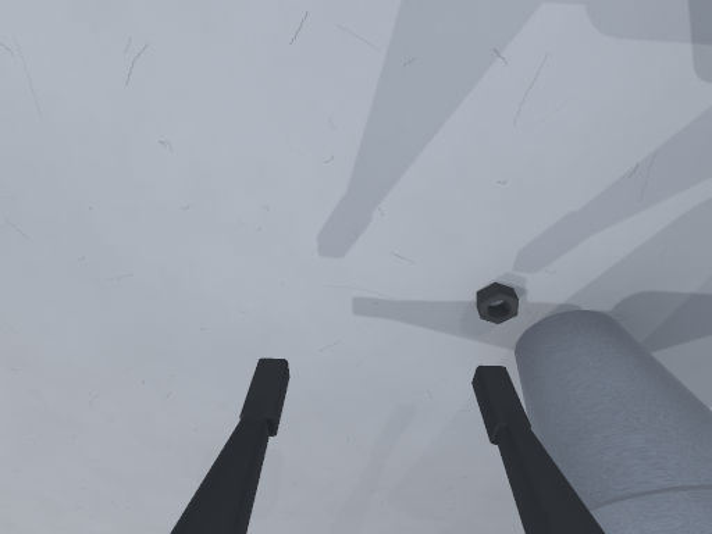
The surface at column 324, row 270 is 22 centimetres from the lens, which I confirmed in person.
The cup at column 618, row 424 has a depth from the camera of 16 centimetres.
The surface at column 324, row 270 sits 22 centimetres from the camera.
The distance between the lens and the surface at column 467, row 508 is 41 centimetres.
